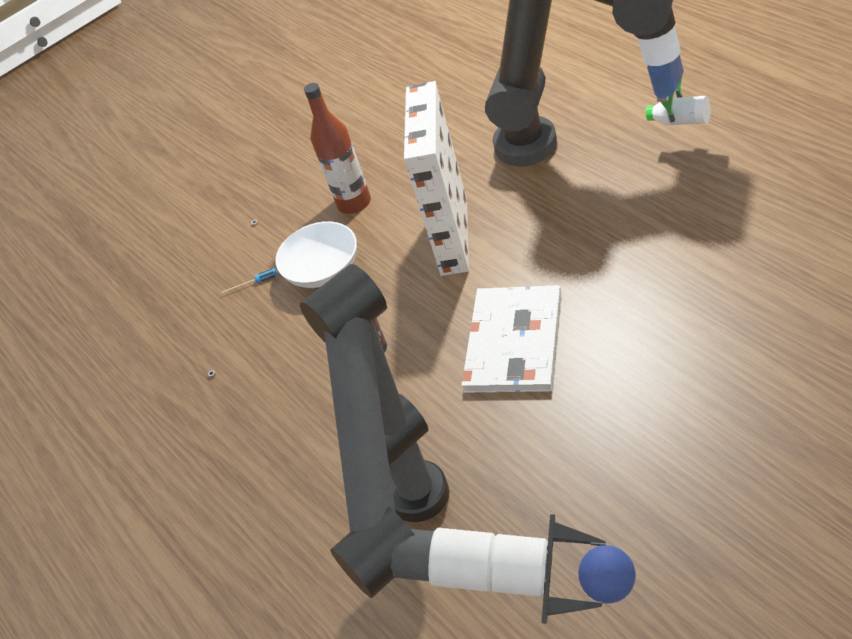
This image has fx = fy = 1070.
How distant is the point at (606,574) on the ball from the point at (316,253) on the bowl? 1.14 m.
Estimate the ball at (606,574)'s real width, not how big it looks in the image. 0.06 m.
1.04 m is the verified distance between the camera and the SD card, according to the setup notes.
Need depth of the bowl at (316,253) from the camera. 2.19 m.
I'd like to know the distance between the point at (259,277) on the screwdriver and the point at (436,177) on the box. 0.48 m.
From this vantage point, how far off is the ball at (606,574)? 1.23 m.
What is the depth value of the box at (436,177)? 1.89 m.
